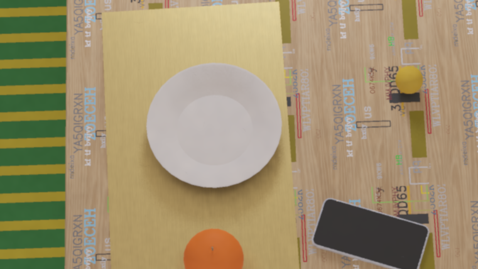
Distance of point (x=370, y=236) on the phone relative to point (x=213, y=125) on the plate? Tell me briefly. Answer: Straight-line distance, point (x=213, y=125) on the plate to point (x=370, y=236) on the phone: 0.28 m.
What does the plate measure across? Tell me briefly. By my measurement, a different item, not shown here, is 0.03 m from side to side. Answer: In reality, the plate is 0.19 m wide.
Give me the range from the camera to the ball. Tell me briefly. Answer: In camera coordinates, the ball has a depth of 2.45 m.
